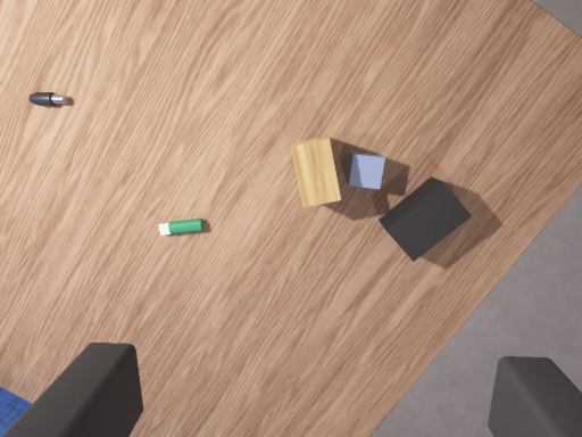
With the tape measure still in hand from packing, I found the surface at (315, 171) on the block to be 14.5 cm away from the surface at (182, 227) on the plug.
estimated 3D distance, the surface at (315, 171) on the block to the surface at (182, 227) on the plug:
14.5 cm
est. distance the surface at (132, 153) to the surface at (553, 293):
119.1 cm
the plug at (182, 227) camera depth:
38.5 cm
